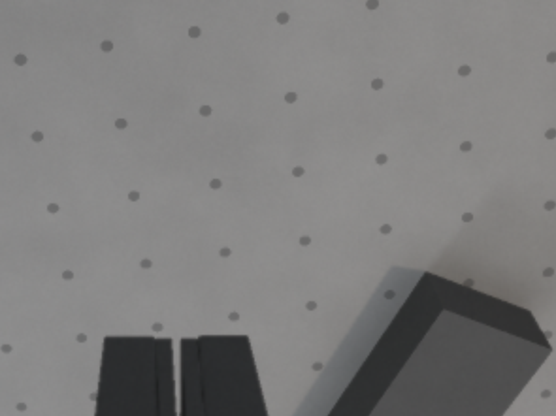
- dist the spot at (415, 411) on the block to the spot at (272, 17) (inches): 6
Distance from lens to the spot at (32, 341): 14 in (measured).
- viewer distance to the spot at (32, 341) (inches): 14
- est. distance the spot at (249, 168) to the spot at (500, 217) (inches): 3
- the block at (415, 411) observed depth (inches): 14
